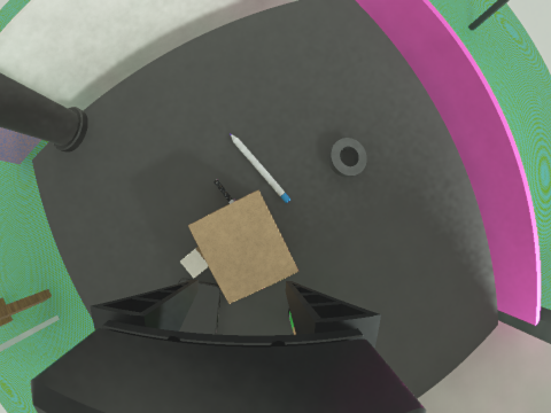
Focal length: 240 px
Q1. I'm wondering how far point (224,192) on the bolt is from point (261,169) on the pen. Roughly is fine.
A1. Just about 6 centimetres.

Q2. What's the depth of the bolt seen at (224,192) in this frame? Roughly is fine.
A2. Maybe 35 centimetres.

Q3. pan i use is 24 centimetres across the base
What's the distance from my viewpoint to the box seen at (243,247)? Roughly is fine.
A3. It's 27 centimetres away.

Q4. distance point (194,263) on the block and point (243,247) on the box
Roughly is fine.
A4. approx 10 centimetres

